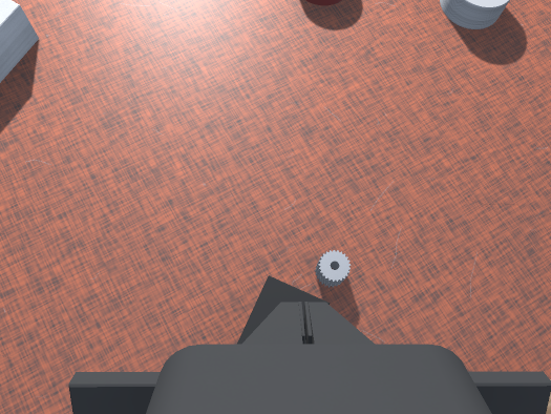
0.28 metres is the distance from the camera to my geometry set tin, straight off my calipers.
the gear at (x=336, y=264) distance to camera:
0.347 metres
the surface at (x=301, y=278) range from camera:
0.356 metres
